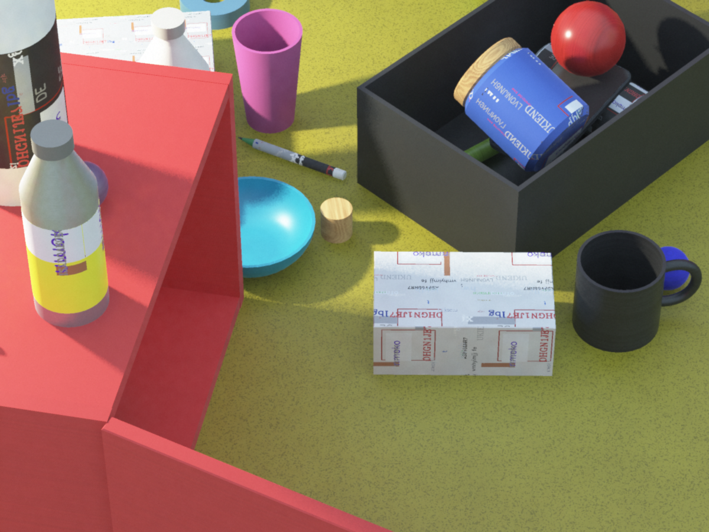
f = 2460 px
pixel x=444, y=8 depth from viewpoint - 2.53 m
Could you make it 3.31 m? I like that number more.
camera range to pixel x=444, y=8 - 2.53 m
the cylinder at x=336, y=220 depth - 2.26 m
